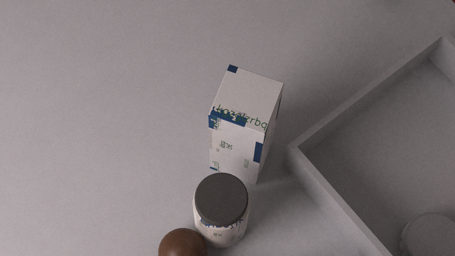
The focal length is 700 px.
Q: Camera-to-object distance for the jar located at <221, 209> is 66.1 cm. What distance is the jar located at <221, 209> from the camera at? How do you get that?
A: Depth = 66.1 cm (from the question)
So the depth is 66.1 cm.
